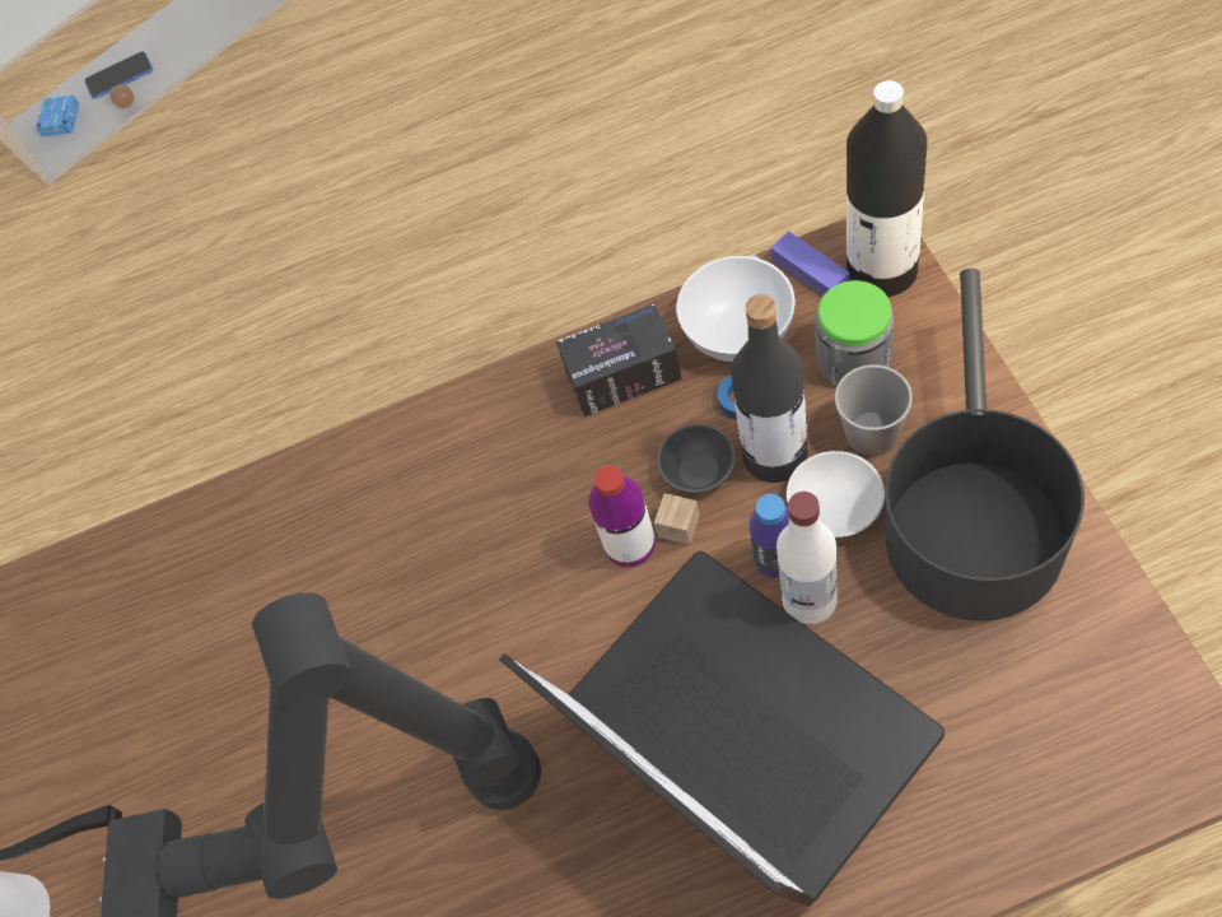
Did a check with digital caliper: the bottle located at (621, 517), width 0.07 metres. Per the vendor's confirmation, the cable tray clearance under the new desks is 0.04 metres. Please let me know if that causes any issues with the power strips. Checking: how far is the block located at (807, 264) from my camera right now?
2.1 metres
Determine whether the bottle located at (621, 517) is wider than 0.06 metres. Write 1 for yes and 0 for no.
1
